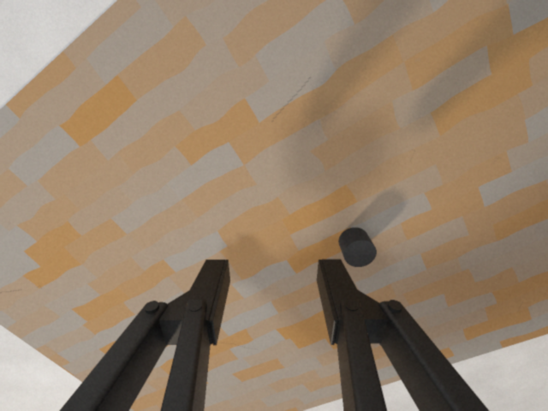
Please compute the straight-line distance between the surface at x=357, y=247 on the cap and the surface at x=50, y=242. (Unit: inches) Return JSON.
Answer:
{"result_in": 7.6}
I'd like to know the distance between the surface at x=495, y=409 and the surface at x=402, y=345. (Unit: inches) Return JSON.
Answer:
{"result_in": 10.2}
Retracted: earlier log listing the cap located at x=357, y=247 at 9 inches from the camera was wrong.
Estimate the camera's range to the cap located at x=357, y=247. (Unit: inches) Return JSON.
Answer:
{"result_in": 5.5}
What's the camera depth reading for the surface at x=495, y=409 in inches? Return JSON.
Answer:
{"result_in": 8.9}
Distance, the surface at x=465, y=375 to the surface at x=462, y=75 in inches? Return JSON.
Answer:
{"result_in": 9.1}
